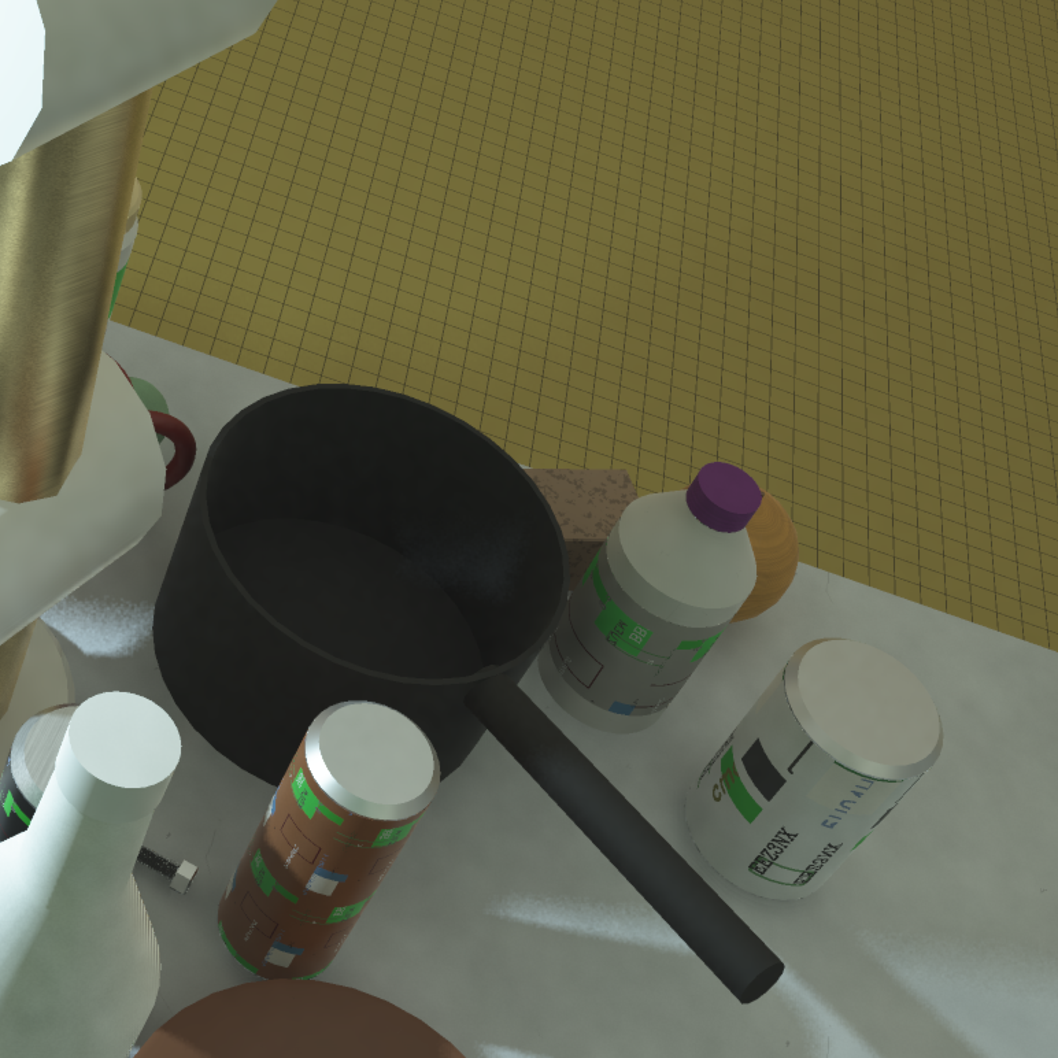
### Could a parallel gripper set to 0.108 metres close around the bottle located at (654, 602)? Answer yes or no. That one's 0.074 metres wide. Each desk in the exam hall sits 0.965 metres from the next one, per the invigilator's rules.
Yes

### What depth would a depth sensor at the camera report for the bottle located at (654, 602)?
1.056 metres

